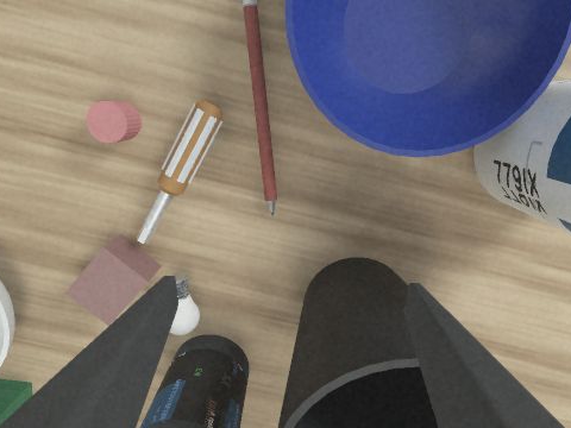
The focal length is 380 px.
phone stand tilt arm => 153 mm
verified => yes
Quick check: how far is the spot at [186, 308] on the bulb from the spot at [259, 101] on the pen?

About 123 mm

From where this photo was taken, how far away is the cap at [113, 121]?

About 190 mm

